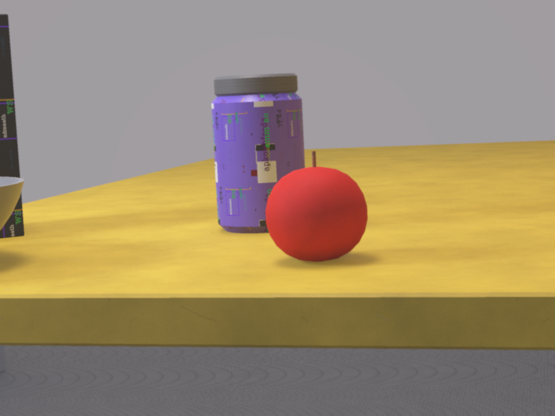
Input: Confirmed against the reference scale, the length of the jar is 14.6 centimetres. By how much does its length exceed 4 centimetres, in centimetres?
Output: 10.6 centimetres
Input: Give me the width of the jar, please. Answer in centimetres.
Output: 8.5 centimetres
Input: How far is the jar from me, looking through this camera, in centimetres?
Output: 100.4 centimetres
